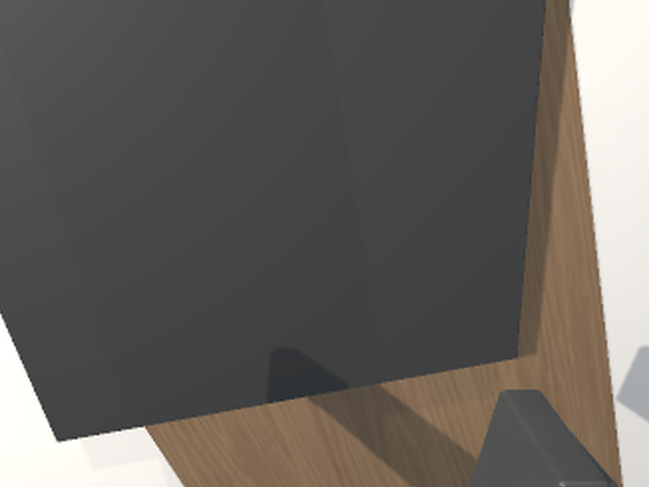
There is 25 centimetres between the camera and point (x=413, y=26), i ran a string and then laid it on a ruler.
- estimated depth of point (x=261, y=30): 24 centimetres
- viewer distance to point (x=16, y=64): 22 centimetres
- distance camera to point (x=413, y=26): 25 centimetres
